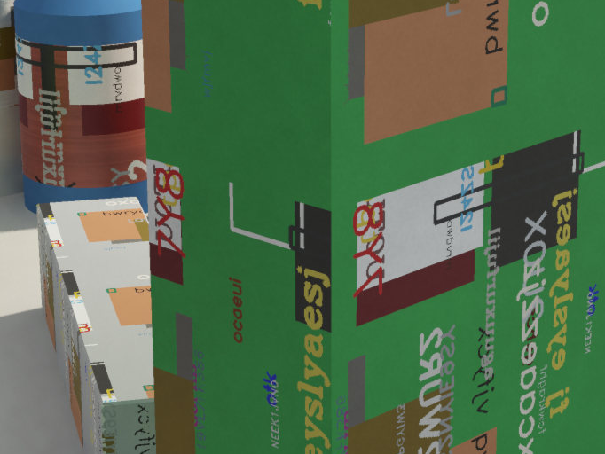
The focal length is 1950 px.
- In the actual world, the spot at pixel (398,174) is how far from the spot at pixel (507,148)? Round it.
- 4 cm
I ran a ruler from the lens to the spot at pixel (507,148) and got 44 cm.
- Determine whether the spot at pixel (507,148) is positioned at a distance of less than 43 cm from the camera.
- Nope
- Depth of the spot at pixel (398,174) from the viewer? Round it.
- 41 cm
